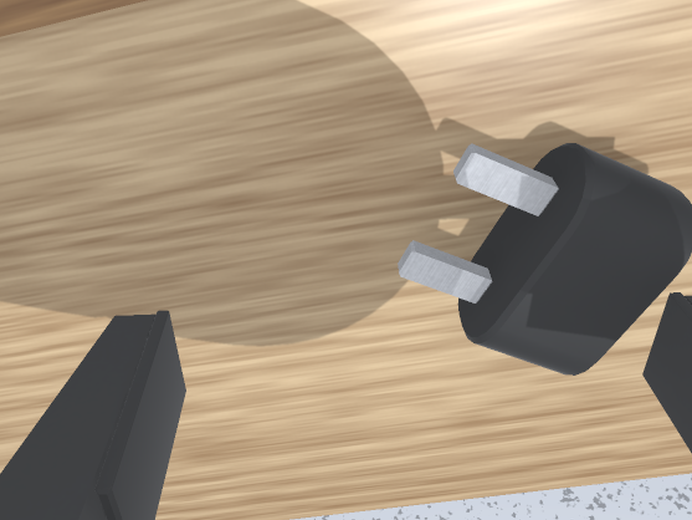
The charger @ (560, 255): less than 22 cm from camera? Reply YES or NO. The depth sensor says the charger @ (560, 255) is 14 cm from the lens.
YES
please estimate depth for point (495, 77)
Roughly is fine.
15 cm
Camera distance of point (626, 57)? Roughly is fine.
15 cm
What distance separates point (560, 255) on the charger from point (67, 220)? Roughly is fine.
13 cm
